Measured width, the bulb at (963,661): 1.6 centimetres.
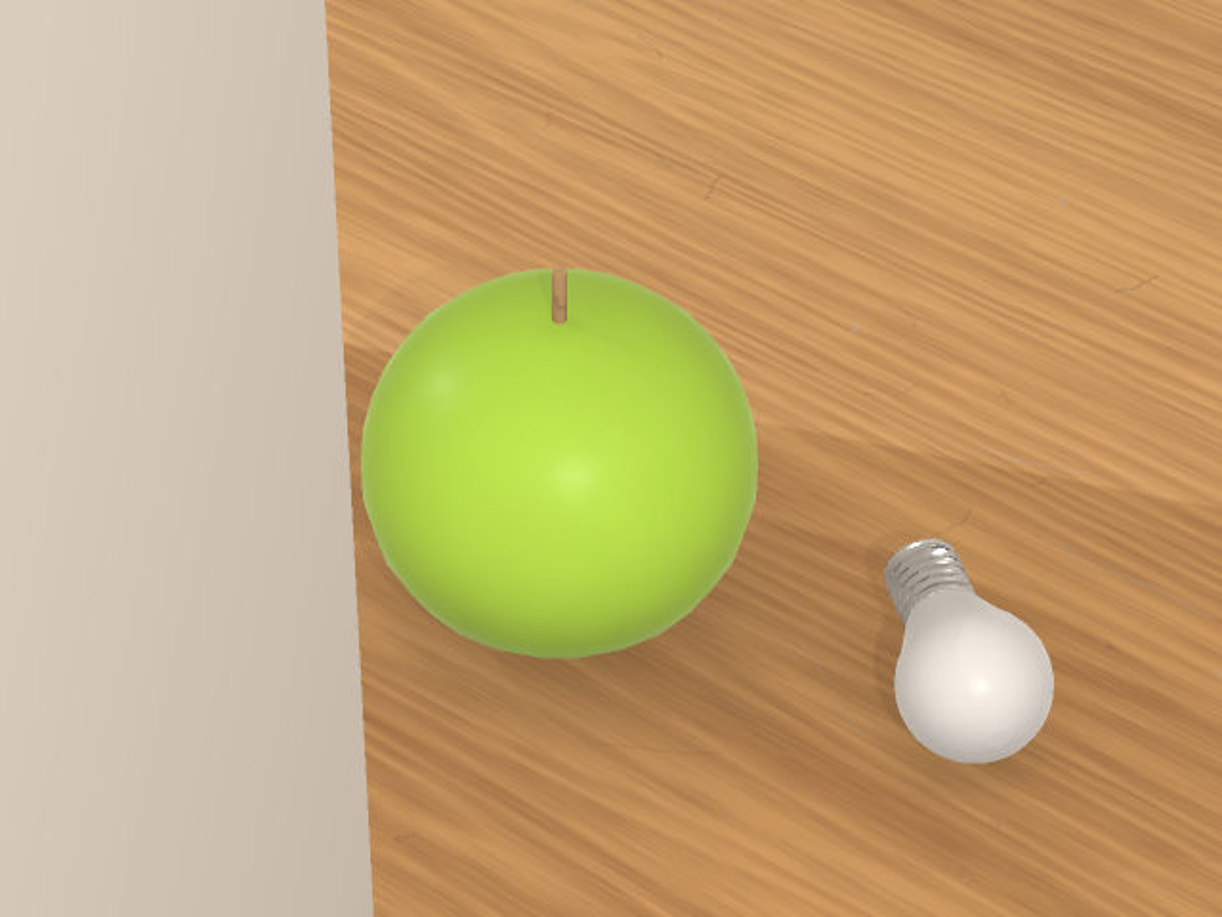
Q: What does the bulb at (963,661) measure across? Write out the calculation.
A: True size ≈ 1.6 cm (as stated)
There's nothing to calculate: the width is 1.6 cm.
